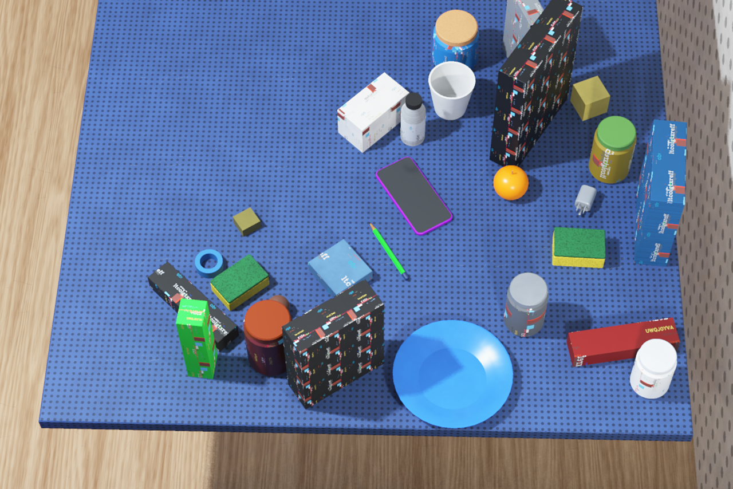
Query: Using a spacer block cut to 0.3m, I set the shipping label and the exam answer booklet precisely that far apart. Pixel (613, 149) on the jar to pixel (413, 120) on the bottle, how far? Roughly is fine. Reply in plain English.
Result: Just about 0.4m.
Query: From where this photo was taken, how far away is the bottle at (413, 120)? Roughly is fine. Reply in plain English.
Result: Somewhere near 2.9m.
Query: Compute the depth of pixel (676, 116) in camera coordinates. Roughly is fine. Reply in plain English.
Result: About 3.8m from the camera.
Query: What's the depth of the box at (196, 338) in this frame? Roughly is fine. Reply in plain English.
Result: The depth is 2.6m.
